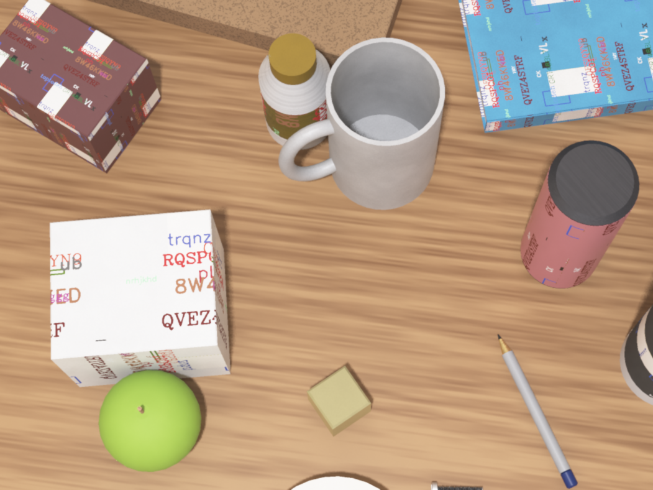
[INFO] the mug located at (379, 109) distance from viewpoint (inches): 33.3
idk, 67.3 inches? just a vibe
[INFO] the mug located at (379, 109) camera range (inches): 33.3
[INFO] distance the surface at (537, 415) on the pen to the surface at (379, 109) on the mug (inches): 9.3
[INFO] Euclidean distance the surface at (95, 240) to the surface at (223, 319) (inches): 3.8
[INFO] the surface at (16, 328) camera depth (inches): 32.1
